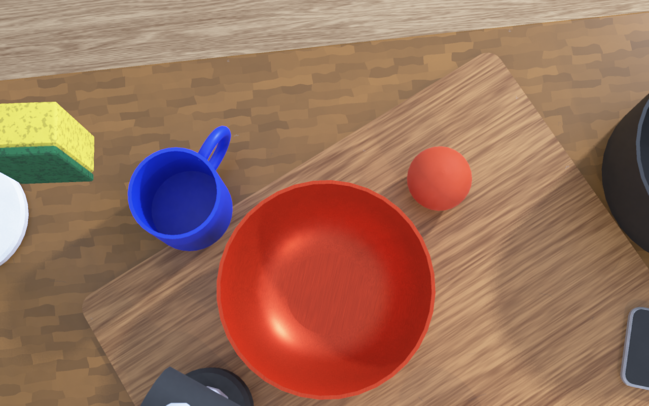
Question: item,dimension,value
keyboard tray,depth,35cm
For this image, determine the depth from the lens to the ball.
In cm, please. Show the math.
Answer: Physical size ≈ 5.5 cm
Edges: (412, 160), (465, 196)
Apparent size = √((465 − 412)² + (196 − 160)²) = 64 px
Focal length ≈ 820 px
Depth = focal length × physical size / apparent size = 820 × 5.5 / 64 = 70.5 cm
